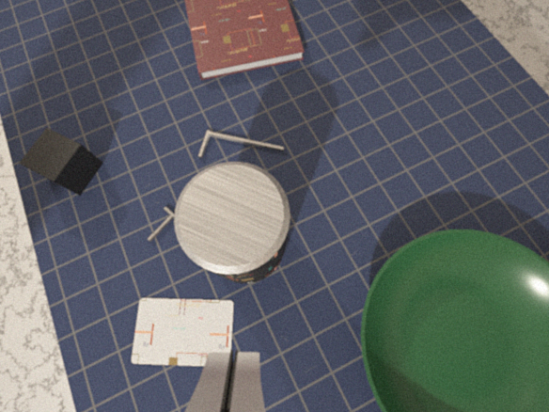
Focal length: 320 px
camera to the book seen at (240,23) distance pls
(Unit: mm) Relative to the camera, the book seen at (240,23) sits at a depth of 365mm.
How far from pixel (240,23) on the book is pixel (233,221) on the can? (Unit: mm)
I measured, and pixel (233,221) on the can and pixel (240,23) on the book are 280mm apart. Taking depth into account, pixel (233,221) on the can and pixel (240,23) on the book are 280mm apart.
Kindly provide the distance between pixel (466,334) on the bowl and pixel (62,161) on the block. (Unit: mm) Between pixel (466,334) on the bowl and pixel (62,161) on the block, the distance is 388mm.
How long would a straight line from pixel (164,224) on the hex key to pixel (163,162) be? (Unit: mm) The 3D distance between pixel (164,224) on the hex key and pixel (163,162) comes to 69mm.
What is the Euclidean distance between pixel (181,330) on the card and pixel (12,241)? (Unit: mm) From pixel (181,330) on the card to pixel (12,241) it is 980mm.
